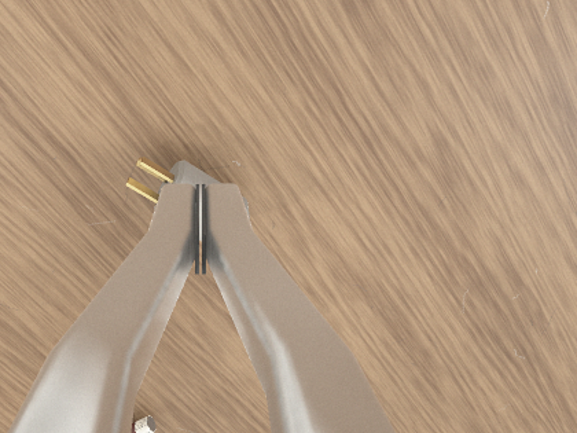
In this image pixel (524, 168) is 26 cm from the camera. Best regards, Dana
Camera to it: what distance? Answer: 26 cm.
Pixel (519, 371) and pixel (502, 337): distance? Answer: 3.2 cm.
